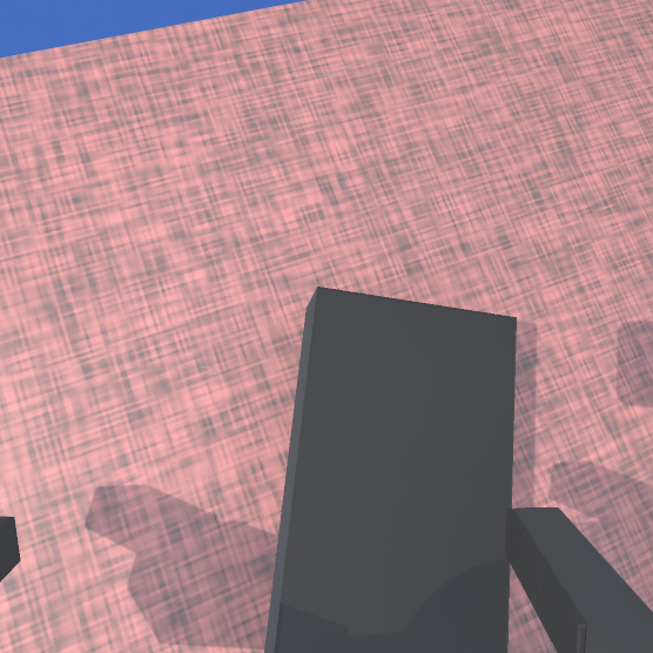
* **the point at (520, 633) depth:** 15 cm
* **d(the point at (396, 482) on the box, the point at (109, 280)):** 9.7 cm
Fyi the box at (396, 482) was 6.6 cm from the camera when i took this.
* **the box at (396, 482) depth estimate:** 6.6 cm
